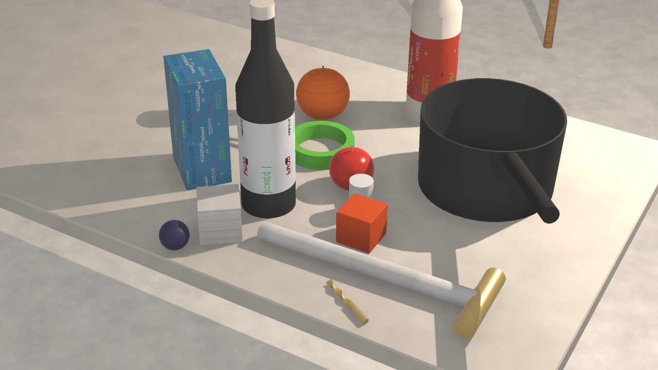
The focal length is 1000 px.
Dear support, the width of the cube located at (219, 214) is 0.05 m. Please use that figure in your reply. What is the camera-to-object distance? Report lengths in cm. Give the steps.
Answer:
Physical span = 5.0 cm, as given
Opposite edges: (198, 216), (240, 213)
Span in the image = √((240 − 198)² + (216 − 213)²) = 42 px
Depth = focal length × physical span ÷ span in the image = 1000 × 5.0 ÷ 42 = 119.0 cm
